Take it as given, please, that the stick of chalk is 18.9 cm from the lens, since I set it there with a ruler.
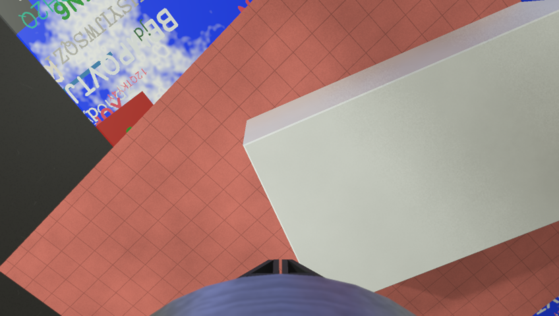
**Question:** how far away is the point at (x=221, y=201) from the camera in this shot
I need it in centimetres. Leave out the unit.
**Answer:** 31.2

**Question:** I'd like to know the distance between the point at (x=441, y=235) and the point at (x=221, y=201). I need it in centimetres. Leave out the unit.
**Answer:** 14.7

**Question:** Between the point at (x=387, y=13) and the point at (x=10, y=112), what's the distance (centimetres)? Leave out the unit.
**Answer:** 115

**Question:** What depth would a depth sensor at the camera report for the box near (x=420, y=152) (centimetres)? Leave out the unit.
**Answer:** 24

